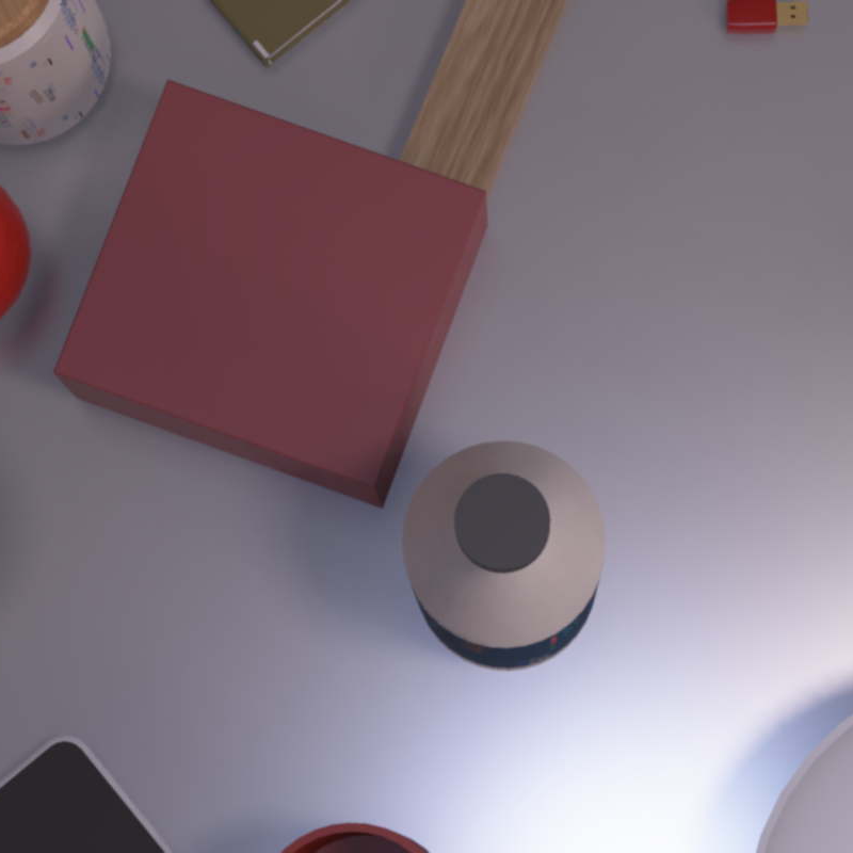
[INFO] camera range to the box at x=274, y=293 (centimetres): 105
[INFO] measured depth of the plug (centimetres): 110.9
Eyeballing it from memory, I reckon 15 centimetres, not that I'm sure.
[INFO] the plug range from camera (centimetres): 110.9
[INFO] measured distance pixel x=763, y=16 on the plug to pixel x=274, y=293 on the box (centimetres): 22
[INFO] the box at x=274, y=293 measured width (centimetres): 12.7
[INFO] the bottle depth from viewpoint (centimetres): 90.7
